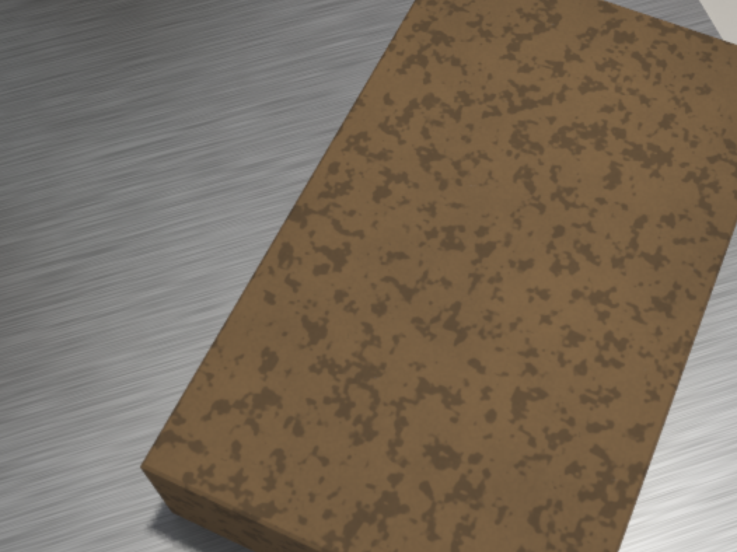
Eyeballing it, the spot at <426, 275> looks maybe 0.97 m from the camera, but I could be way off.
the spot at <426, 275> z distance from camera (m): 0.236
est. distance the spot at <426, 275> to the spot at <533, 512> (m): 0.058
